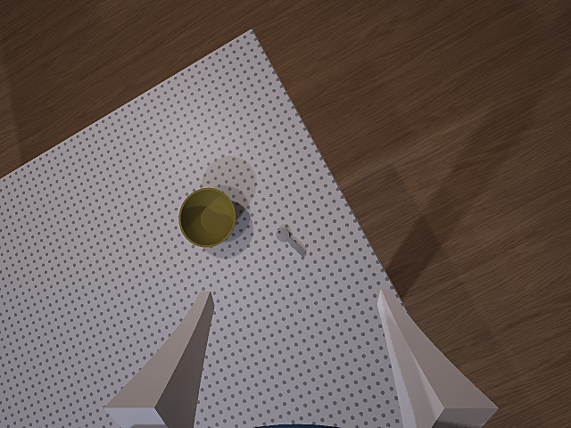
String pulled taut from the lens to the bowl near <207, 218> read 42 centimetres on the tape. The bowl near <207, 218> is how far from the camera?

42 centimetres

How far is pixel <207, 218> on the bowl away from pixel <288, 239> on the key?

12.6 centimetres

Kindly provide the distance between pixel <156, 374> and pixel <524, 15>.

155.8 centimetres

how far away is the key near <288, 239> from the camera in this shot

40.2 centimetres

